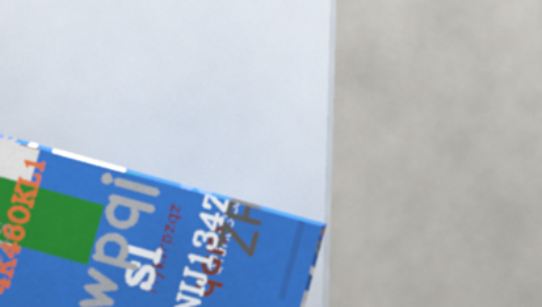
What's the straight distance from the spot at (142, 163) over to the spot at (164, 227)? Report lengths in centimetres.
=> Roughly 18.7cm
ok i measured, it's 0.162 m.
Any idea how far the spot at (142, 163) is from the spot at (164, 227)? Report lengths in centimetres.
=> 16.2cm
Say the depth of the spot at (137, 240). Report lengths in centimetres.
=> Roughly 27.3cm
